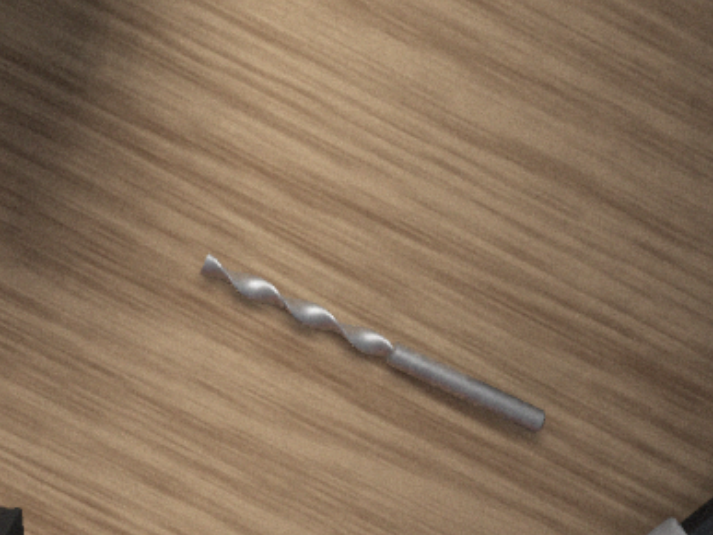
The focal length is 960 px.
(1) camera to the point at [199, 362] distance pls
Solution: 0.172m or so.
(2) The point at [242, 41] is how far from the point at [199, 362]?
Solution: Roughly 0.057m.
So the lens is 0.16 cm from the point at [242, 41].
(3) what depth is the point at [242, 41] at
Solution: About 0.158m, going by the photo. Is 0.16 cm a typo?
